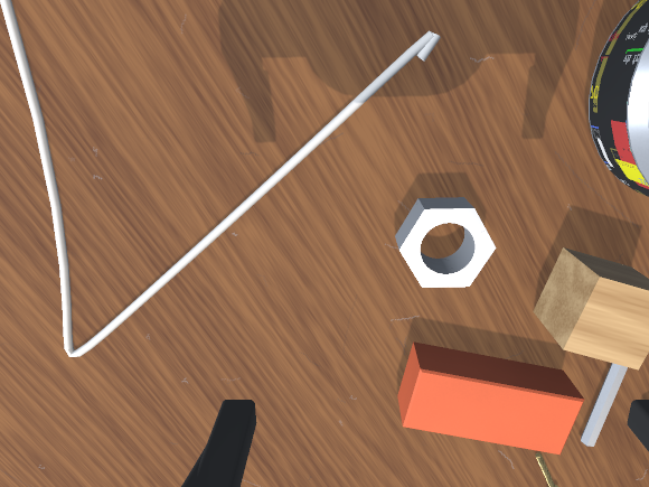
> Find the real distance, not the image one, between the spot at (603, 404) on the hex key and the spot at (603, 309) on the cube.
~70 millimeters
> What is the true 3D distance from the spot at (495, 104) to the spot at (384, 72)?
~44 millimeters
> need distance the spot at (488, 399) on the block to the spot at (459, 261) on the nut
~59 millimeters
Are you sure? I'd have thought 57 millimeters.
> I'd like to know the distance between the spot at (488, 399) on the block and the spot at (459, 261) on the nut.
~59 millimeters
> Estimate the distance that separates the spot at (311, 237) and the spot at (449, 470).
~139 millimeters
